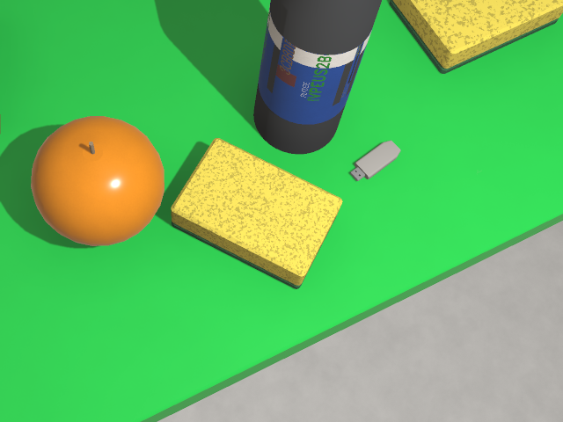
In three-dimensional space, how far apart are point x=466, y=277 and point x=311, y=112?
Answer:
108.3 centimeters
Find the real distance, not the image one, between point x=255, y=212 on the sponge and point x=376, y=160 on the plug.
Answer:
Roughly 10.2 centimeters.
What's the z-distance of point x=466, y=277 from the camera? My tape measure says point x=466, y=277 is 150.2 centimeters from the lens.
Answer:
It's 150.2 centimeters away.
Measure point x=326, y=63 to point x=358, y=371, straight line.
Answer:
It comes to 103.5 centimeters.
